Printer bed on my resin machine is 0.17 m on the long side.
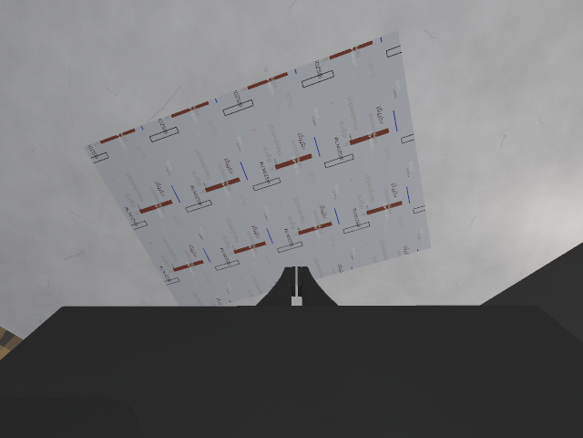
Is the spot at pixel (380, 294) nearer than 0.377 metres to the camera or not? Yes.
